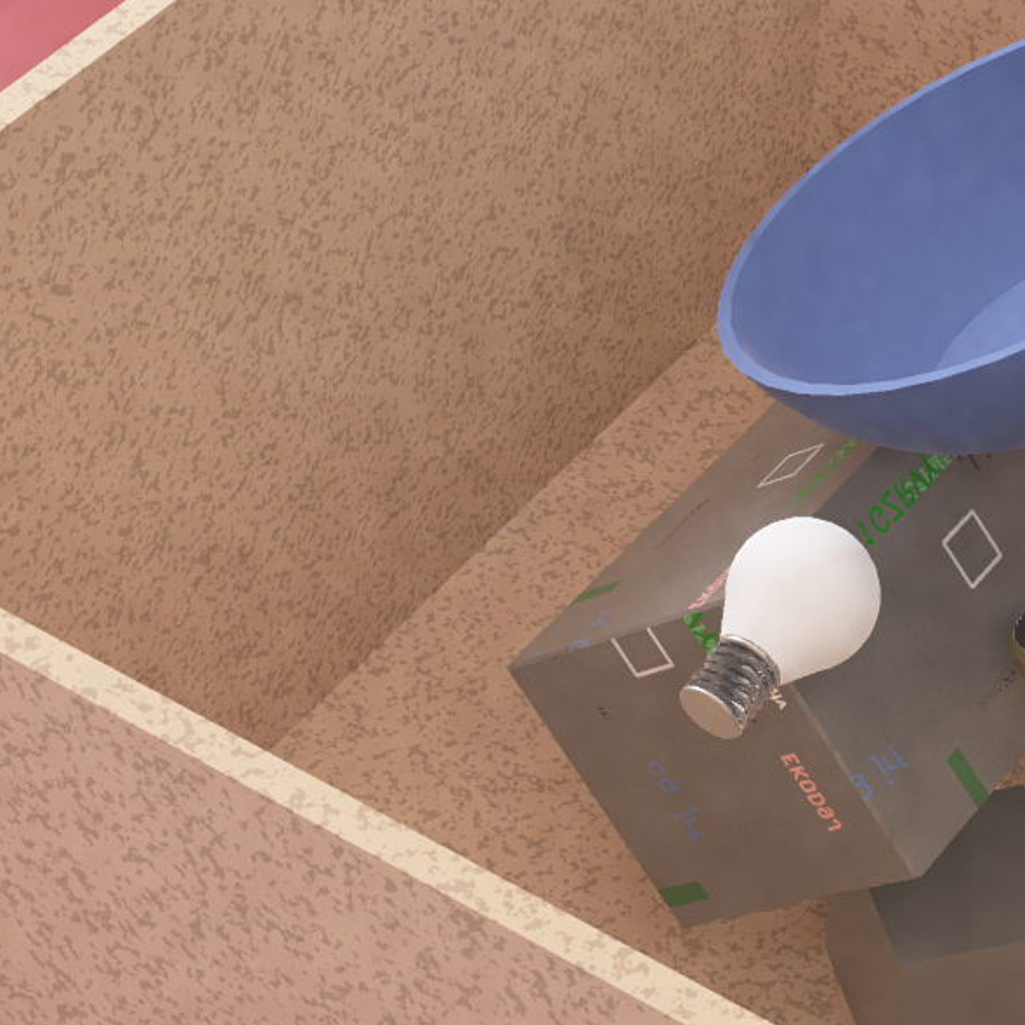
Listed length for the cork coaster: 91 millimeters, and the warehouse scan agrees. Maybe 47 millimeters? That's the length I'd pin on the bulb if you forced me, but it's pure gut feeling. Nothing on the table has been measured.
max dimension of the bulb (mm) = 39
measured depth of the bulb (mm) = 731
